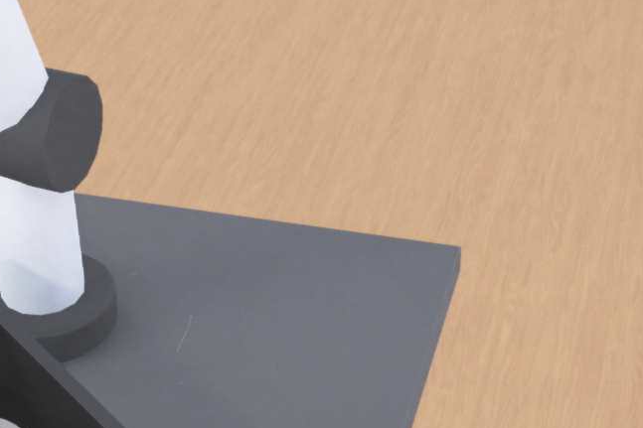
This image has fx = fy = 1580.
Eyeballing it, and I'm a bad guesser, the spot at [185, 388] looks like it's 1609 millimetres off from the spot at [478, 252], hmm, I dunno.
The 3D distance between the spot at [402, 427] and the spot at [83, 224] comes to 380 millimetres.
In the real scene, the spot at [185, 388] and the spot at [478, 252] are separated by 1656 millimetres, point to point.
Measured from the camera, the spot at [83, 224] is 1407 millimetres away.
